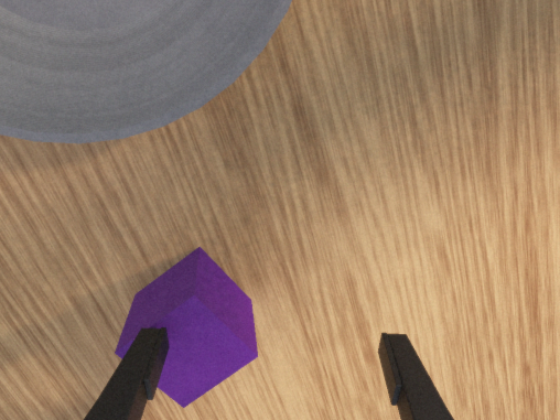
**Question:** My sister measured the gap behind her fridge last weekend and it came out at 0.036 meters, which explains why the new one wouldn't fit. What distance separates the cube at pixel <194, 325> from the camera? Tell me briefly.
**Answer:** Its depth is about 0.138 meters.

